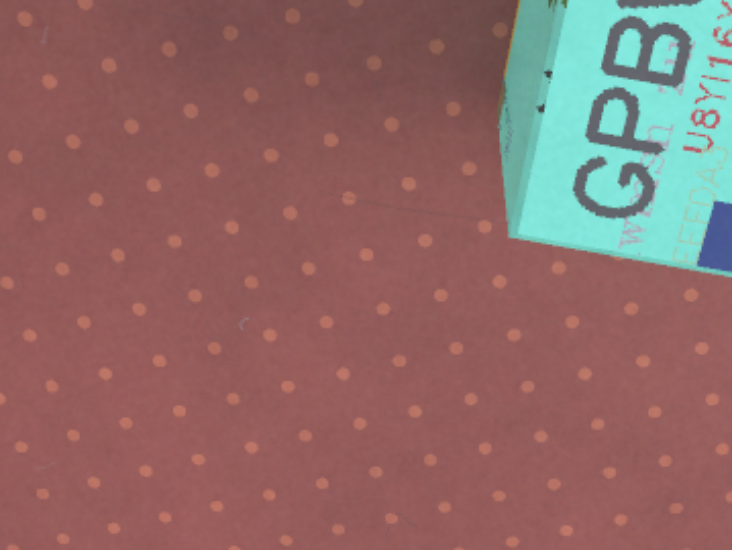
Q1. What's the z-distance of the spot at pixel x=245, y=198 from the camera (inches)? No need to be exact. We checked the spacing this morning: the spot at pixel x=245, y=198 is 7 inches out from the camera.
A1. It's 7 inches away.

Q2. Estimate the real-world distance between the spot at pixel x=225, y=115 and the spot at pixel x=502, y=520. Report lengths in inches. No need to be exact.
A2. It comes to 4 inches.

